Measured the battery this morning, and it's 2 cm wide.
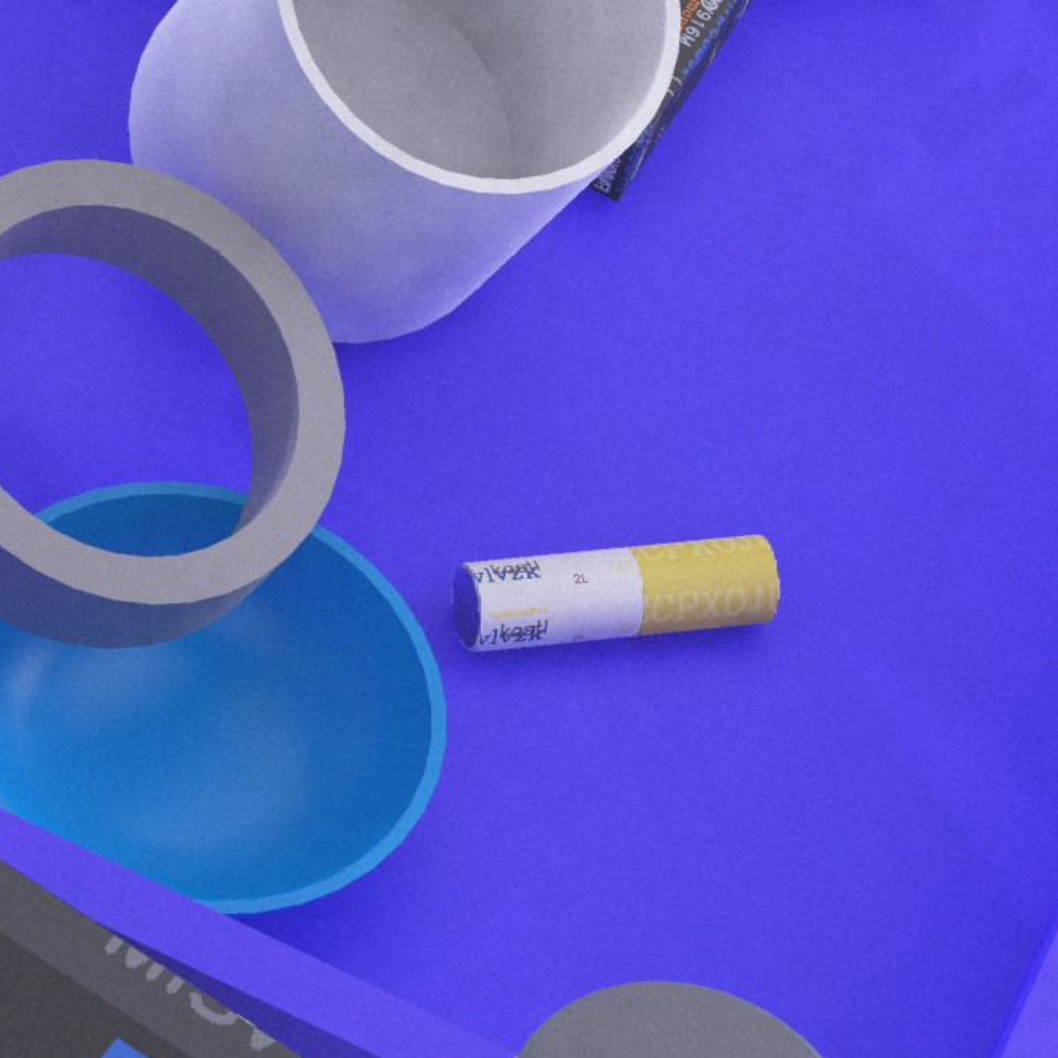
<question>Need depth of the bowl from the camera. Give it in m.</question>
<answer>1.91</answer>
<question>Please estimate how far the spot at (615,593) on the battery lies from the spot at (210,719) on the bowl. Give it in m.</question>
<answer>0.1</answer>
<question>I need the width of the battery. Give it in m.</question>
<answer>0.02</answer>
